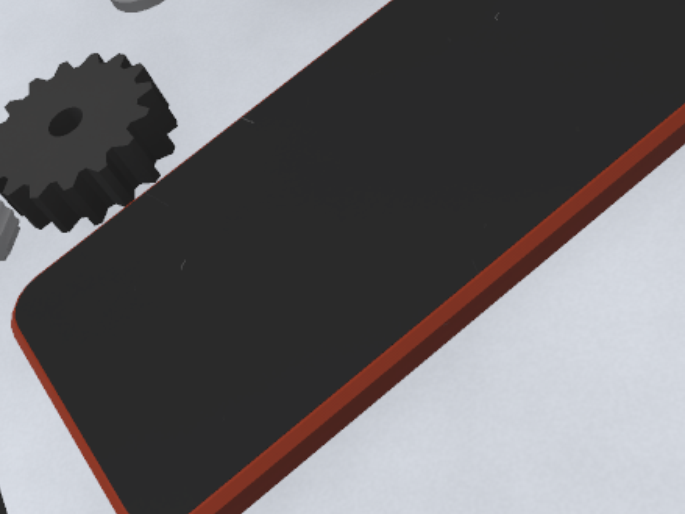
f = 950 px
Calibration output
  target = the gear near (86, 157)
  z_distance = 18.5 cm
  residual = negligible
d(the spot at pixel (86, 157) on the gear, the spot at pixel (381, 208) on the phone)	6.3 cm.
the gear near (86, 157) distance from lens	18.5 cm.
